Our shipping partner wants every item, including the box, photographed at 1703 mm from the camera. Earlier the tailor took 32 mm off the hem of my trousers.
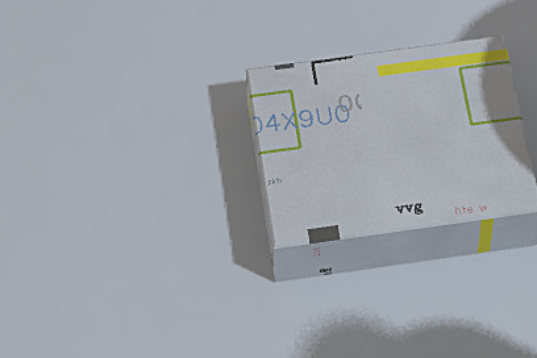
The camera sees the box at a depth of 820 mm.
